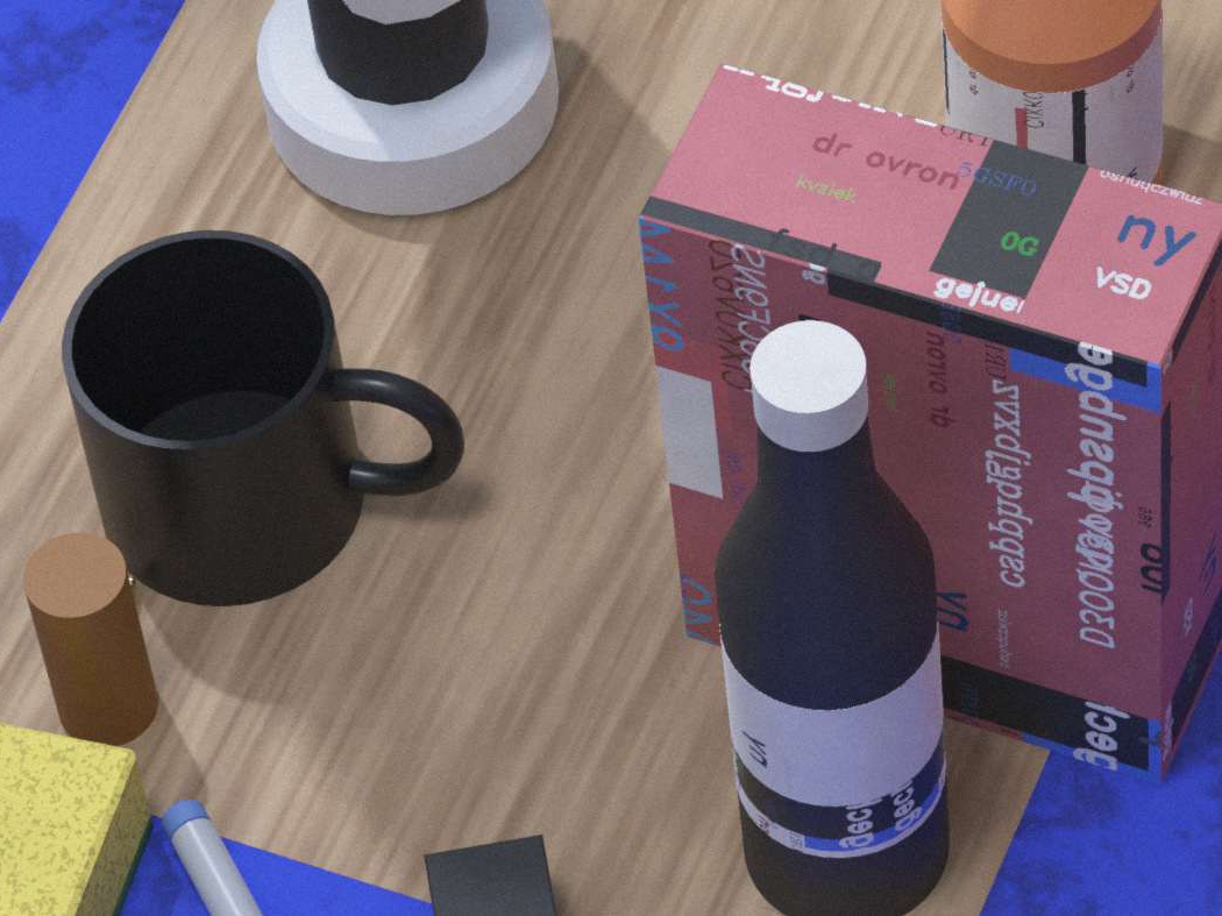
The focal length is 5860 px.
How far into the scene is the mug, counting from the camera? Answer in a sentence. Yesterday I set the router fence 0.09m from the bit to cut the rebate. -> The mug sits about 1.81m away.
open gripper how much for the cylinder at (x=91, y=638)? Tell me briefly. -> Somewhere near 0.03m.
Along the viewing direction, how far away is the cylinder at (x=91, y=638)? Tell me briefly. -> Estimated at 1.71m.
